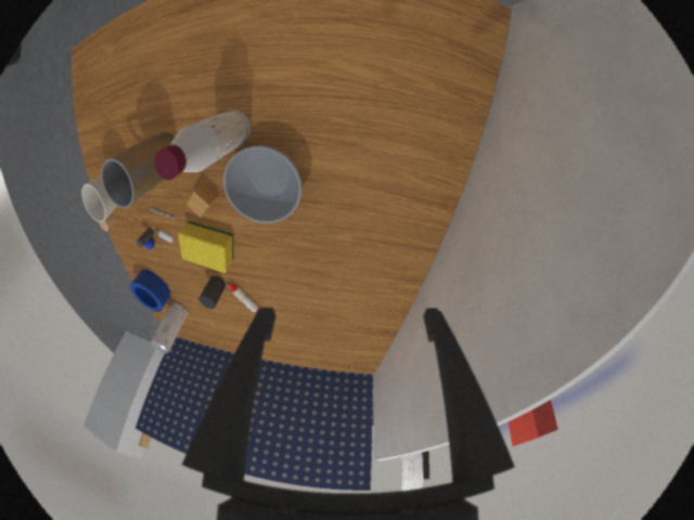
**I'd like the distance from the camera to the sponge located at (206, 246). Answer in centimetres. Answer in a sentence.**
The distance between the lens and the sponge located at (206, 246) is 34.8 centimetres.

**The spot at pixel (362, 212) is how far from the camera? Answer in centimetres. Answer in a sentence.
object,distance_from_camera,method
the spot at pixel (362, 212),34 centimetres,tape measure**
The spot at pixel (362, 212) sits 34 centimetres from the camera.

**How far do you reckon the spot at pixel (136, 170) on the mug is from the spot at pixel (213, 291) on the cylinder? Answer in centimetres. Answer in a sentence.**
A straight line from the spot at pixel (136, 170) on the mug to the spot at pixel (213, 291) on the cylinder would be 27.7 centimetres long.

